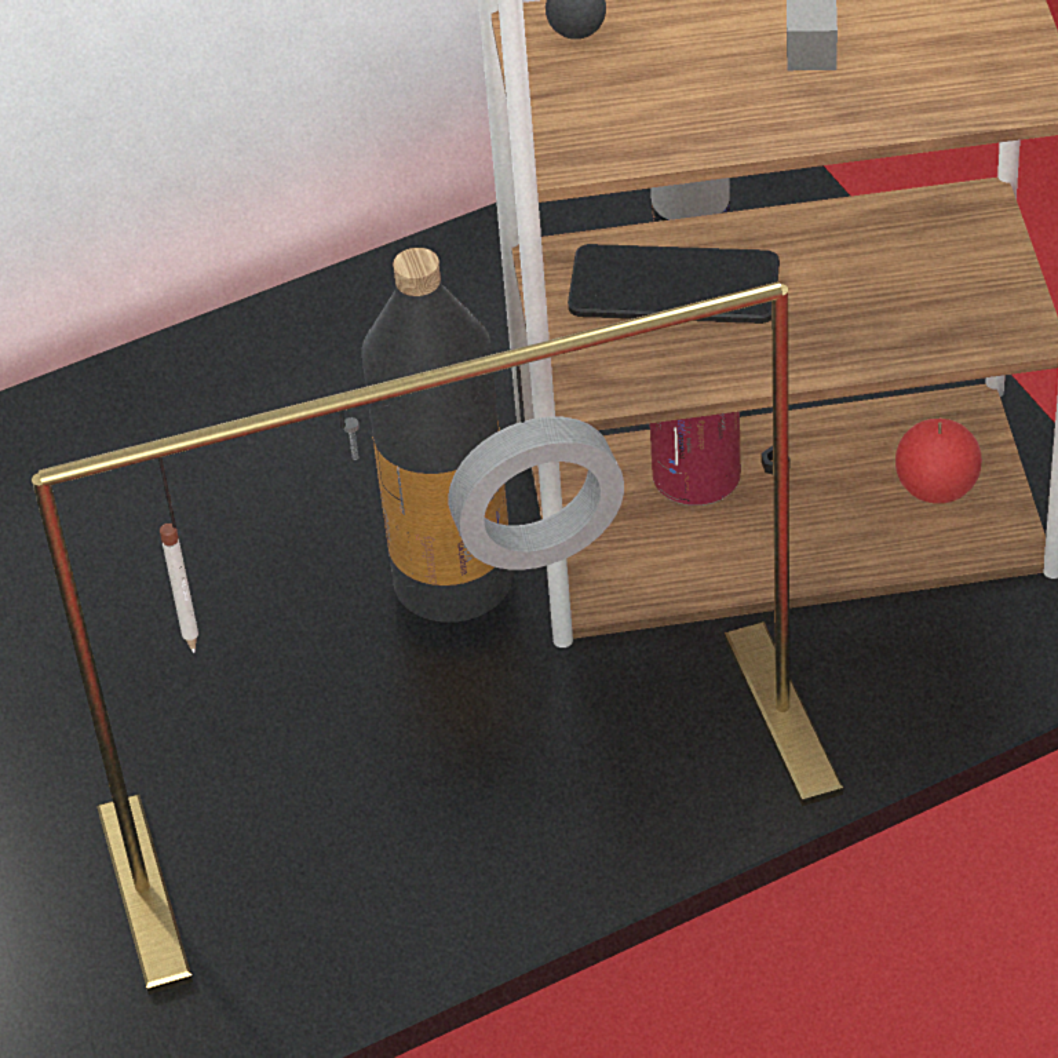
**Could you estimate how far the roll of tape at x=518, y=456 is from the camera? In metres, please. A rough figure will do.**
2 m

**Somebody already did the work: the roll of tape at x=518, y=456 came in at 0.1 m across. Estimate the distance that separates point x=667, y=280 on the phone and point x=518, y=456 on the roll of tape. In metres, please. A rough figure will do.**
0.3 m

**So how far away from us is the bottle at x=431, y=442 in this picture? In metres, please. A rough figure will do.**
2.1 m

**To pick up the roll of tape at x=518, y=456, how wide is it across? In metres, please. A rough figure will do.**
0.1 m

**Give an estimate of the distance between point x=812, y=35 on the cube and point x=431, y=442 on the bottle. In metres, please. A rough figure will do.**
0.4 m

